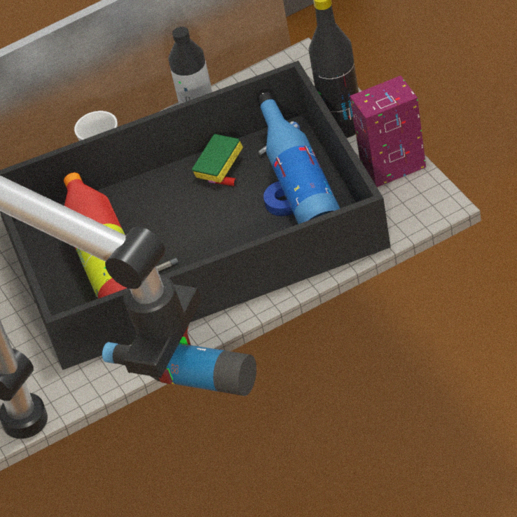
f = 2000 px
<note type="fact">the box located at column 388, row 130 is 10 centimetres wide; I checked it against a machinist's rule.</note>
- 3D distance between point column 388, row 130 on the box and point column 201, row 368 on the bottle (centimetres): 70
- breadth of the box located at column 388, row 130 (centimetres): 10
